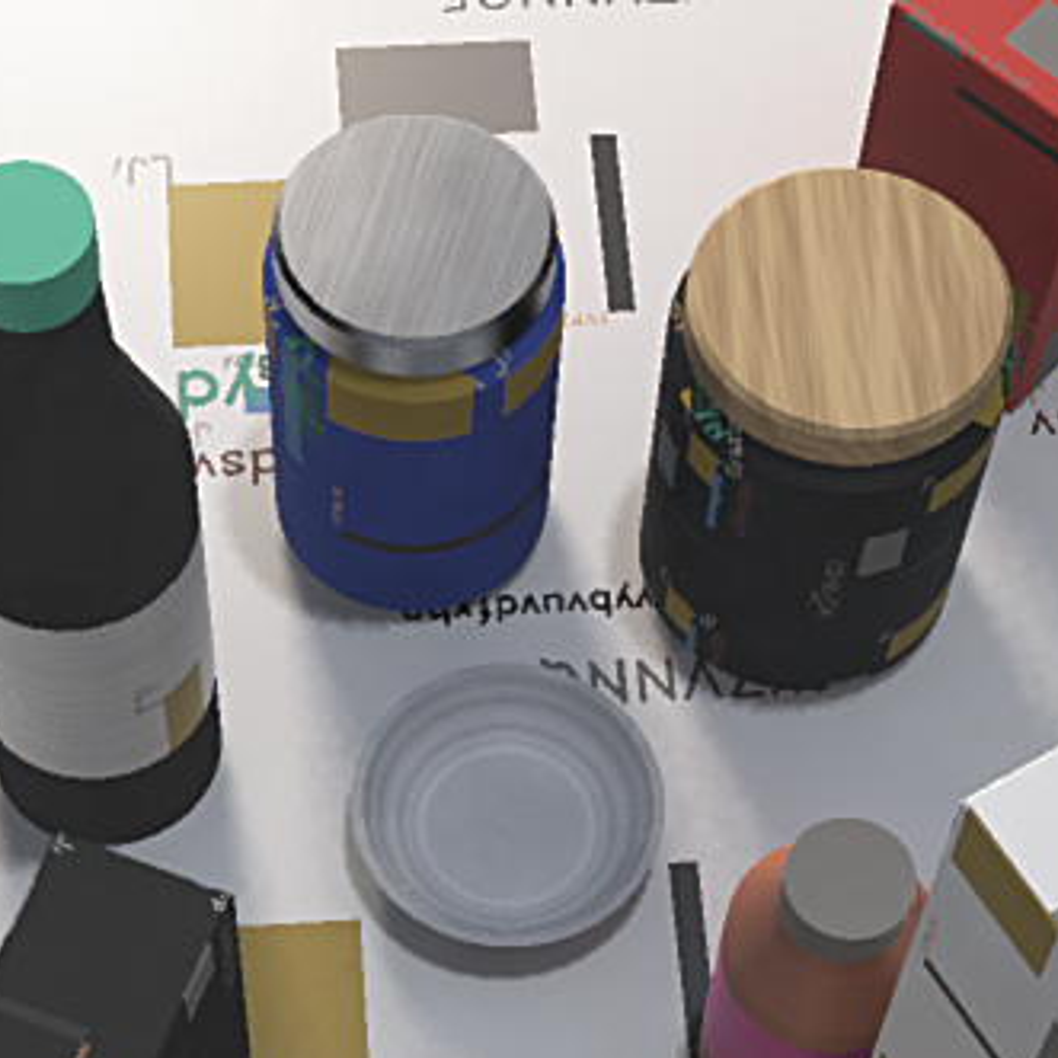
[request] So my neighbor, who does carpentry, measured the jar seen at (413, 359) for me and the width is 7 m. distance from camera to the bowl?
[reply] 86.7 cm
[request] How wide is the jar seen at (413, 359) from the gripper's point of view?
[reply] That 7 m doesn't fit this picture. I'd estimate 7 cm.
